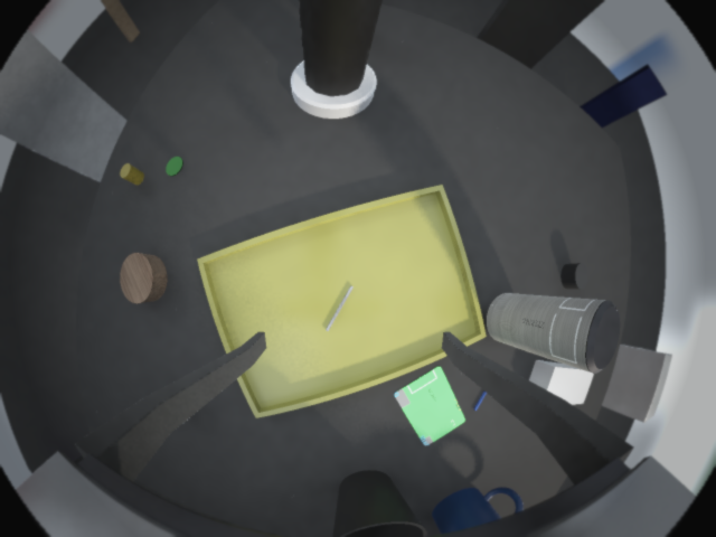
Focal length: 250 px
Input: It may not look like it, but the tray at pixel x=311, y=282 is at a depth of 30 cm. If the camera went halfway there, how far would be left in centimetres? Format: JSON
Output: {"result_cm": 15}
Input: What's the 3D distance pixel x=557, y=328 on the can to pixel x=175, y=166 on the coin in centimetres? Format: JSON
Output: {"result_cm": 51.8}
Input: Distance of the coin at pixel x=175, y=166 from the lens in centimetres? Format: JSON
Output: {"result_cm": 28.1}
